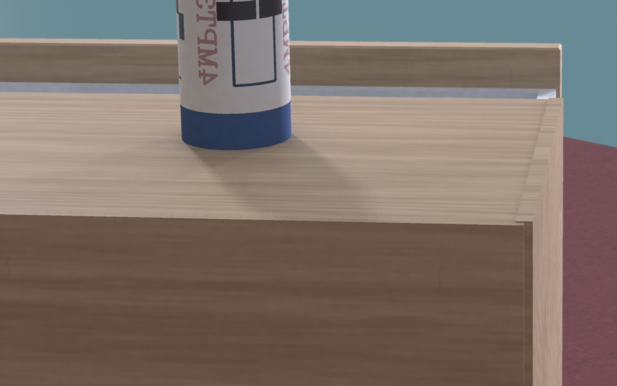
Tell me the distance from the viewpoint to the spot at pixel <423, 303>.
~0.858 m
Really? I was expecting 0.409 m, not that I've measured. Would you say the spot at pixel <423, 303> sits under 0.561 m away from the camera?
No
